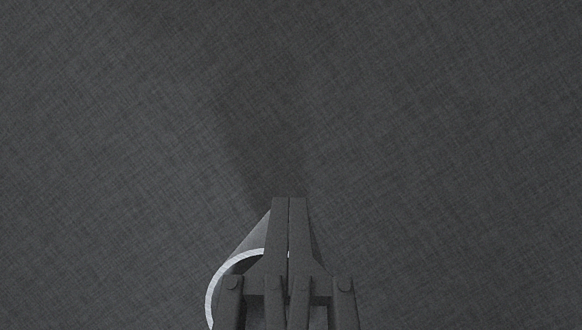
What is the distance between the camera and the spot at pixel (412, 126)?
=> I'd say 20.6 cm.
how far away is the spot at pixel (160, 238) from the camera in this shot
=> Maybe 23.2 cm.
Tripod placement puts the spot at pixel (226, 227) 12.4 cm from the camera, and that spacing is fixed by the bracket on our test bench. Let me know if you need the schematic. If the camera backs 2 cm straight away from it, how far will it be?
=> That would be 14.4 cm.
